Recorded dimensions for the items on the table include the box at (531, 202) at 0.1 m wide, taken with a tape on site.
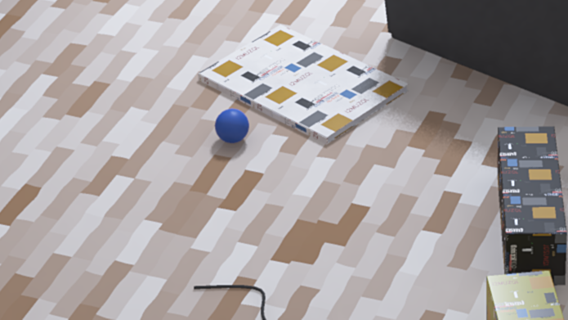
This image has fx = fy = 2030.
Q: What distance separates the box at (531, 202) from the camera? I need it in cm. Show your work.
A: Real span = 10.0 cm (as stated)
Endpoints: (499, 208), (563, 203)
Span in pixels = sqrt((563 - 499)^2 + (208 - 203)^2) = 64 px
Depth = focal length * real span / span in pixels = 2030 * 10.0 / 64 = 317.2 cm
